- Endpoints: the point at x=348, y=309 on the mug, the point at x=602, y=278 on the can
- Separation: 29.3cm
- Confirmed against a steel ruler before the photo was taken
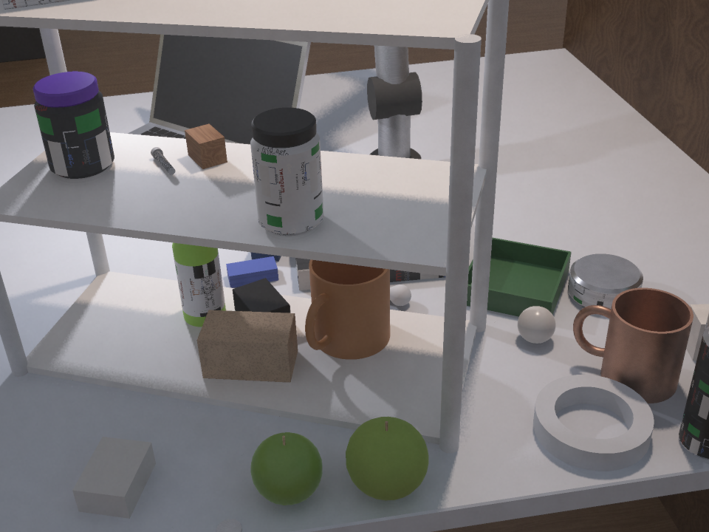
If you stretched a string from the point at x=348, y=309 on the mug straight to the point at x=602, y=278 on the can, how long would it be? 29.3cm.
